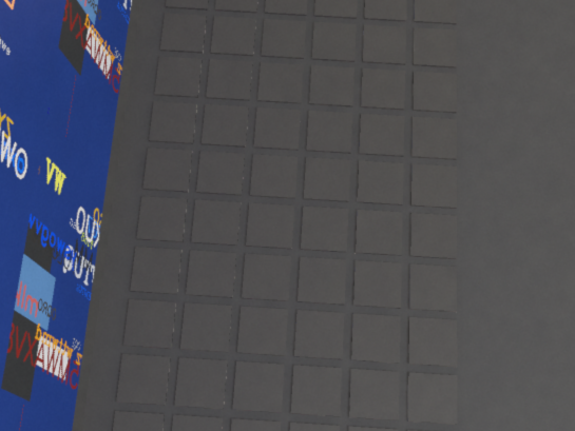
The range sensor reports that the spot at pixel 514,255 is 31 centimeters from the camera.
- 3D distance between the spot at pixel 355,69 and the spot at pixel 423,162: 4.1 centimeters
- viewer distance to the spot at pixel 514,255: 31 centimeters
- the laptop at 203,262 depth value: 30.7 centimeters
